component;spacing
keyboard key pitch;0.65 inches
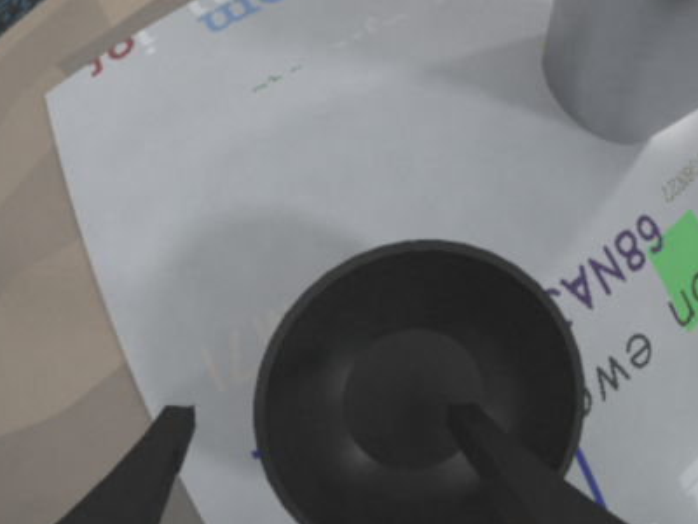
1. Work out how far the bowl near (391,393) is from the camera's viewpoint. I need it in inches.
6
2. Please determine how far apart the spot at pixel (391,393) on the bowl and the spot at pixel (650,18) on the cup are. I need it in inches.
5
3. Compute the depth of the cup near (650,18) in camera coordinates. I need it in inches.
4
